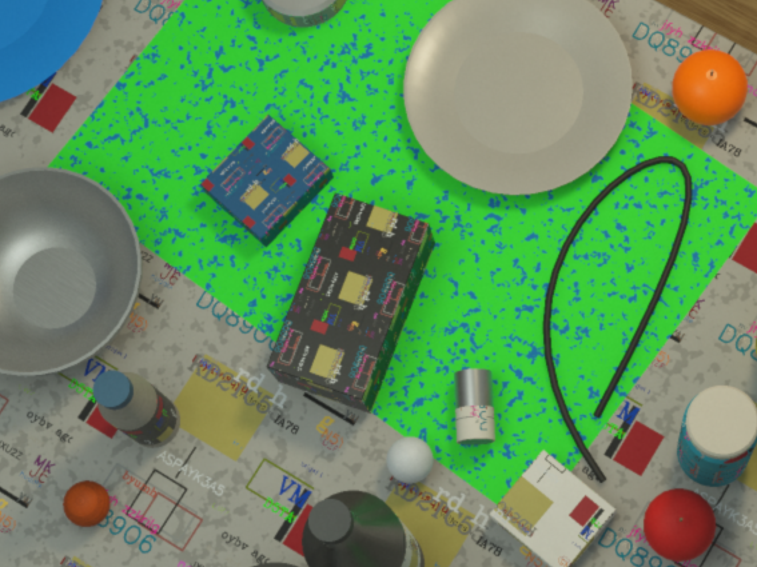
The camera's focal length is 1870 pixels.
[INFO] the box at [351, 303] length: 0.6 ft
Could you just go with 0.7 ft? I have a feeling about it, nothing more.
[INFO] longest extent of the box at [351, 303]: 0.6 ft
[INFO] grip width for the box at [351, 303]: 0.3 ft
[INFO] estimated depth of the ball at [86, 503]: 5.2 ft
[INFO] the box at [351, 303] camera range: 5.2 ft
